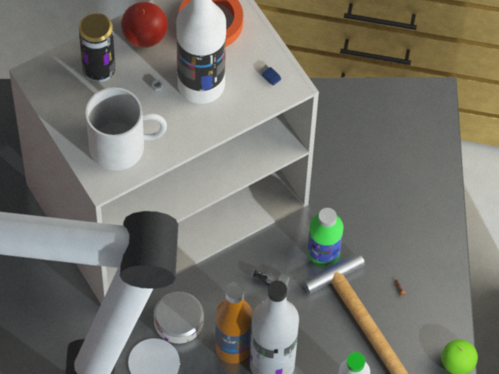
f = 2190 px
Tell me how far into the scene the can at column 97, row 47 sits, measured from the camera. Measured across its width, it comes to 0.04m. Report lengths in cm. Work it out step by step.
Actual span ~ 4.0 cm (as stated)
Edge pixels: (80, 49), (113, 46)
Span in the image = sqrt((113 - 80)**2 + (49 - 46)**2) = 33 px
Distance from the camera = focal length * actual span / span in the image = 2190 * 4.0 / 33 = 265.5 cm
